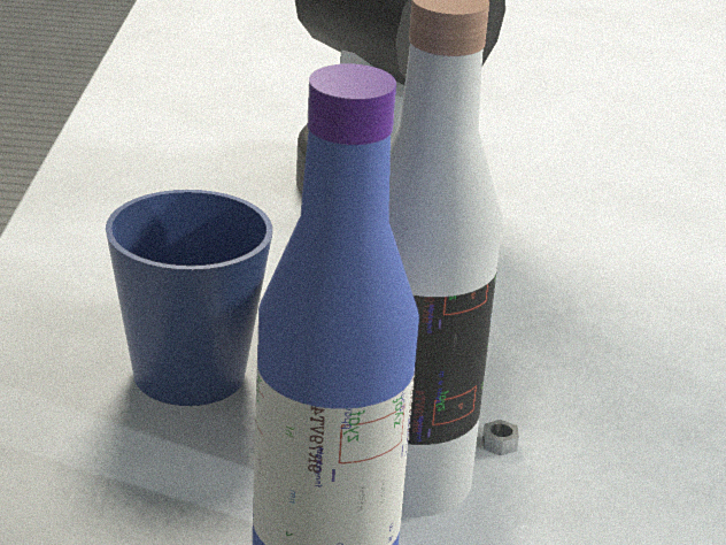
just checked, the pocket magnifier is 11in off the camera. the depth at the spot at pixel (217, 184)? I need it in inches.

38.9in

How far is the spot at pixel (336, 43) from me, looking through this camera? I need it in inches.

36.9in

